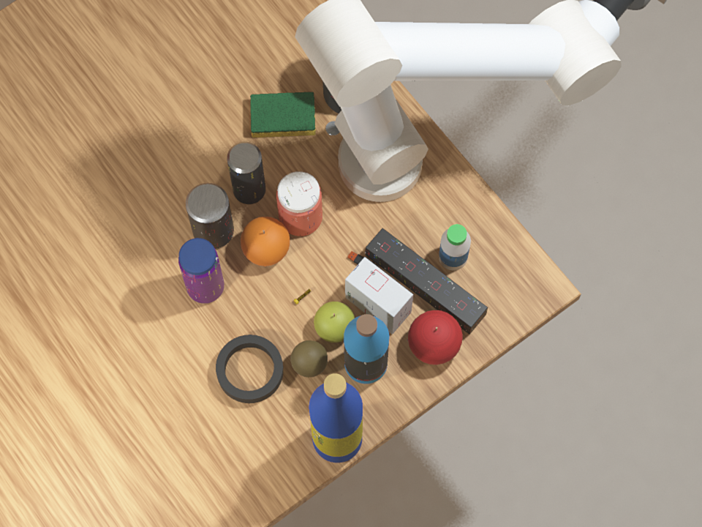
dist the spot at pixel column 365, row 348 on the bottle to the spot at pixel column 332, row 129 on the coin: 45 centimeters.
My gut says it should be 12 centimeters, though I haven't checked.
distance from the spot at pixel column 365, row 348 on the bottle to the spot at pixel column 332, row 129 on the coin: 45 centimeters.
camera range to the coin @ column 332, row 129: 262 centimeters.
